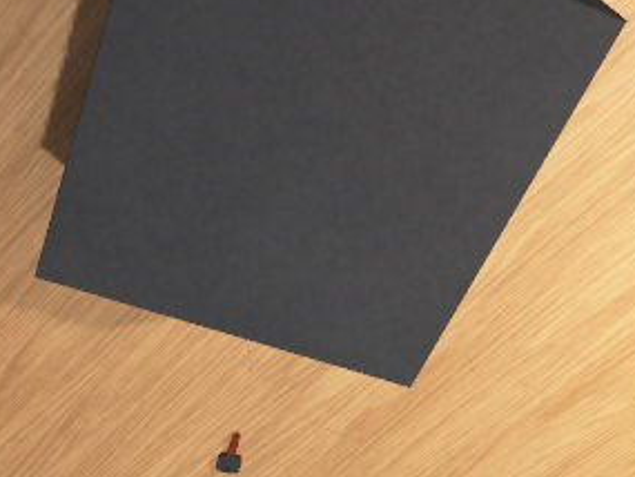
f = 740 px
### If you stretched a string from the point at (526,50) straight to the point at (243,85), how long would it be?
around 128 millimeters

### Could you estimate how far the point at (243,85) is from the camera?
around 330 millimeters

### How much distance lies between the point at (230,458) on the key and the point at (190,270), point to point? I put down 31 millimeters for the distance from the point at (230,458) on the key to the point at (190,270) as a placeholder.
around 264 millimeters

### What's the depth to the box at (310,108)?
around 336 millimeters

